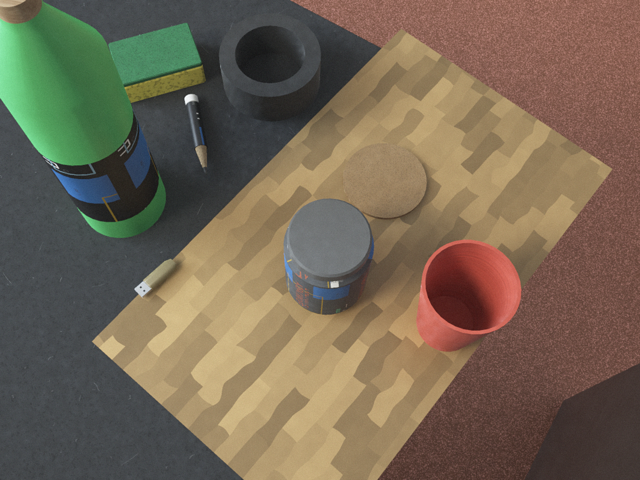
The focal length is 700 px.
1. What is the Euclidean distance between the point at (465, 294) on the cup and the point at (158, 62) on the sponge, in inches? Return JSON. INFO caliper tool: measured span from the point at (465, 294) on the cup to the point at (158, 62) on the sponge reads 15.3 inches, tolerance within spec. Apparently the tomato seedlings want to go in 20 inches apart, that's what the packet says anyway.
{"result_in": 15.3}
